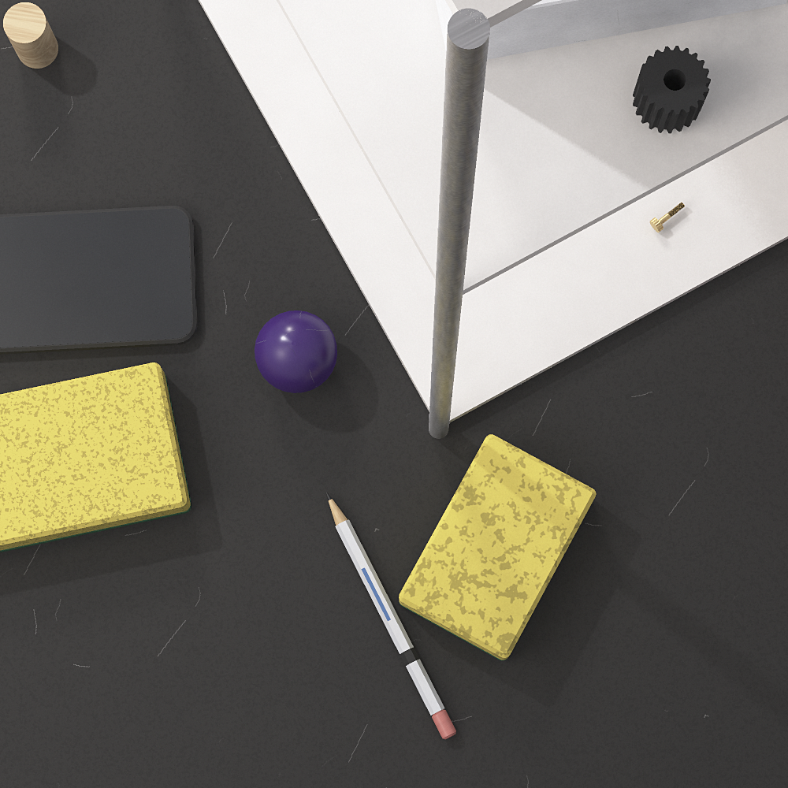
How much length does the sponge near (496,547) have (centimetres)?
9.2
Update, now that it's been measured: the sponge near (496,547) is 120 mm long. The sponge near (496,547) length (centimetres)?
12
